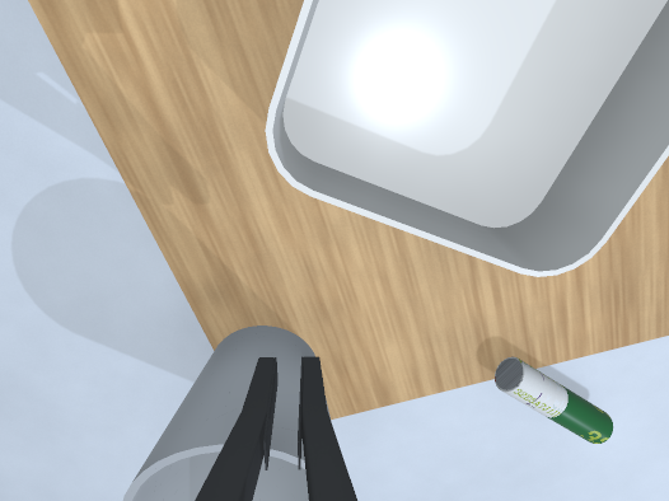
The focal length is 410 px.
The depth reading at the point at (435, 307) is 0.203 m.
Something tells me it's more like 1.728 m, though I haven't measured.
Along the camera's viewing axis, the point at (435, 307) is 0.203 m out.
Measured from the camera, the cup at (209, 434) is 0.133 m away.
